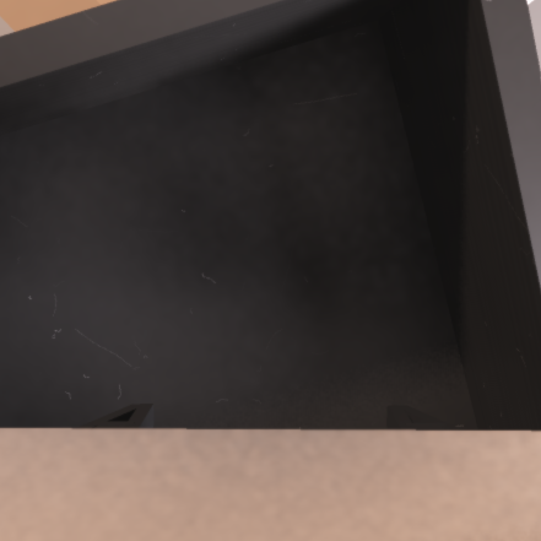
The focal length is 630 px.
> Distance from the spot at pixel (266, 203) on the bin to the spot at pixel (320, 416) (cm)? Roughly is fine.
about 6 cm
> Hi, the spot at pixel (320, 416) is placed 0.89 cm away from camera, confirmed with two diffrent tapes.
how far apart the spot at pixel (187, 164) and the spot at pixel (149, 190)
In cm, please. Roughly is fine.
about 1 cm
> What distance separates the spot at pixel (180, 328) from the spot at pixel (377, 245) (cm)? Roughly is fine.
about 5 cm
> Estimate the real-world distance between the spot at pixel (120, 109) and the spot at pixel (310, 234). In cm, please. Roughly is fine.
about 5 cm
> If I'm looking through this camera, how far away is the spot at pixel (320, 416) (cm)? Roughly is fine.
0.89 cm can't be right. It looks like about 17 cm.
